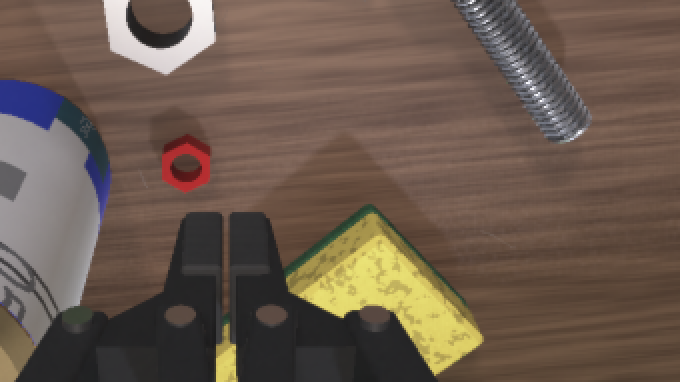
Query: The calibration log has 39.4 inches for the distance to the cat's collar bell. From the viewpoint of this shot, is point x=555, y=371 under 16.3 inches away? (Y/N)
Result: Y
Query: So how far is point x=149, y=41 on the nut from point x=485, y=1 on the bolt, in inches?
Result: 4 inches
